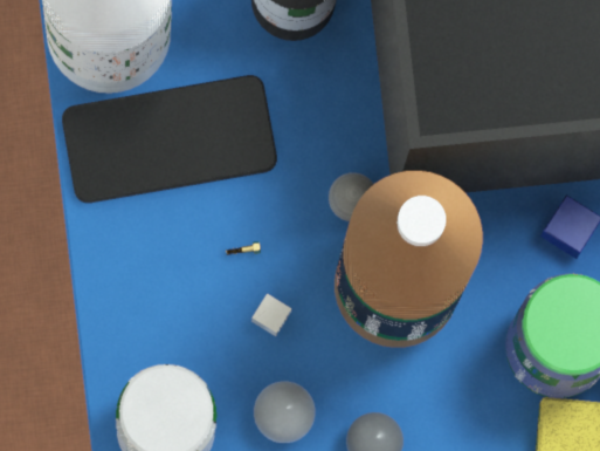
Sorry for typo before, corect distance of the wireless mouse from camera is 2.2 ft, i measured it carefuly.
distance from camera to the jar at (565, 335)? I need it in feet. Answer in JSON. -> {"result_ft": 10.3}
